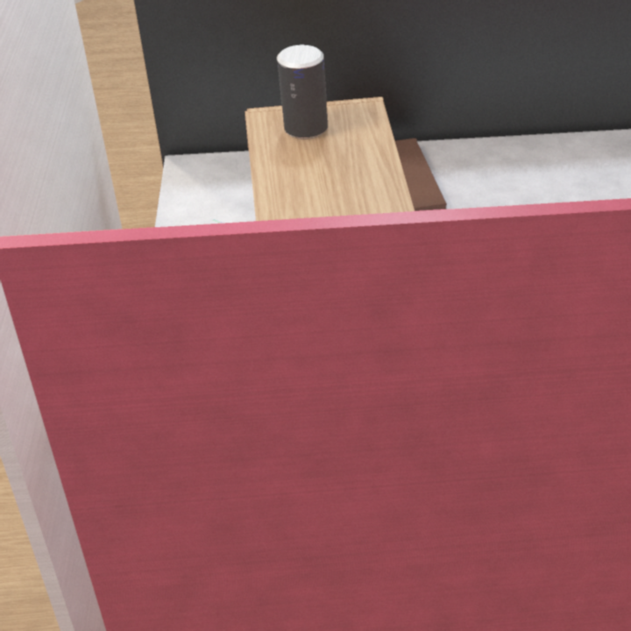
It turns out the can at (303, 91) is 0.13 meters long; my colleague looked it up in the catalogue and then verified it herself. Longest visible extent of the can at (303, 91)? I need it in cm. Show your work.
Physical span ≈ 13.0 cm (from the question)
No estimate is needed, so the answer is 13.0 cm.
